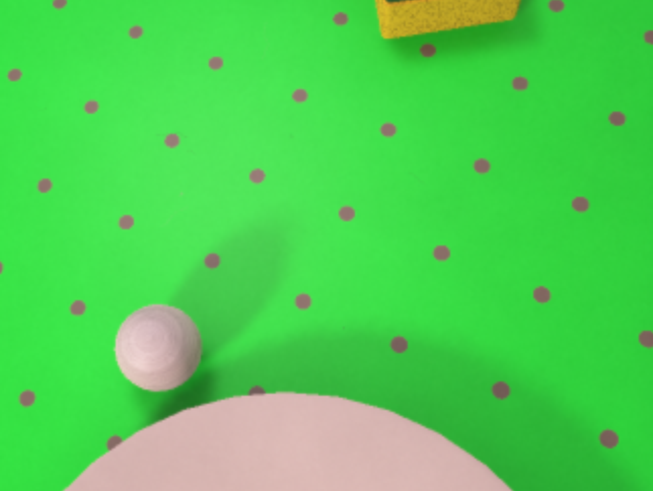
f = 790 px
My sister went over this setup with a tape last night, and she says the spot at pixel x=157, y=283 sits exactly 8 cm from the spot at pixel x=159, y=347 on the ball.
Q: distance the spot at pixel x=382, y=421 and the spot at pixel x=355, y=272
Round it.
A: 11 cm
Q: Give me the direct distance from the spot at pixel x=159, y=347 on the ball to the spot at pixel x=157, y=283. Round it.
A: 8 cm
